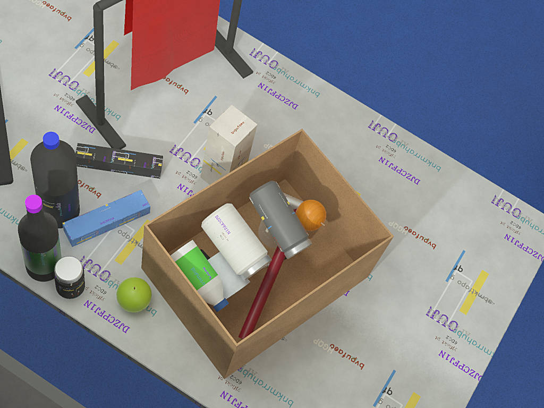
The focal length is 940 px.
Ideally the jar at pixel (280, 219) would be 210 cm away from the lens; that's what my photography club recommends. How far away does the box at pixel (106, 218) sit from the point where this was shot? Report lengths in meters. 2.03 m
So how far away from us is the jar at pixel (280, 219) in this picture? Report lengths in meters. 1.89 m
